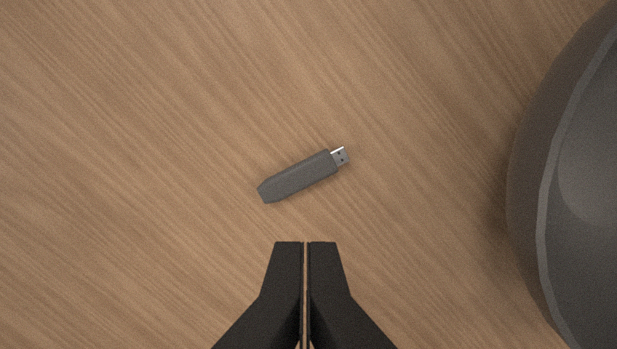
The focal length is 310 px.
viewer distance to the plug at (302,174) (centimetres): 14.2
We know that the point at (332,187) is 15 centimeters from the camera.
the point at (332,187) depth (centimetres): 15
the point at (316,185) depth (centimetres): 14.9
